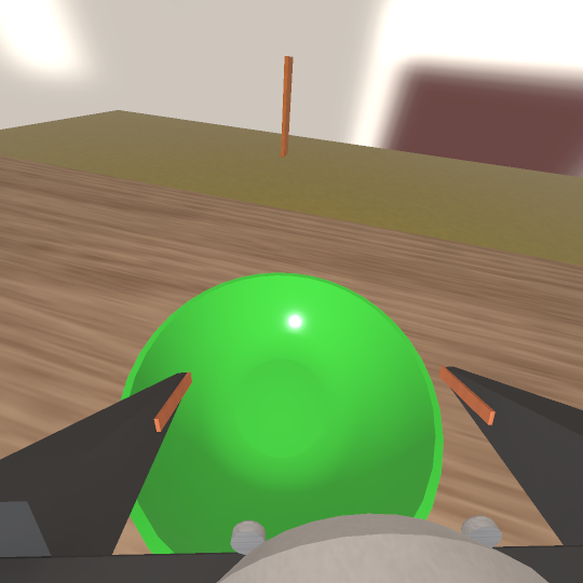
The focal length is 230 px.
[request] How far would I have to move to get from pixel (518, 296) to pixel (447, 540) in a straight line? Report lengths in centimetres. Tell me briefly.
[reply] My estimate is 29 cm.
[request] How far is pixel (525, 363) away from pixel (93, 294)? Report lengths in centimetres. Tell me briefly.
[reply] That's roughly 34 cm.
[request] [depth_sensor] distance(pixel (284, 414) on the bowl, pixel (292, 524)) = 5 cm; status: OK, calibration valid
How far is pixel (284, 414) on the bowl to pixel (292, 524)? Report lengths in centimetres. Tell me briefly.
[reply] The stated value is 5 cm.
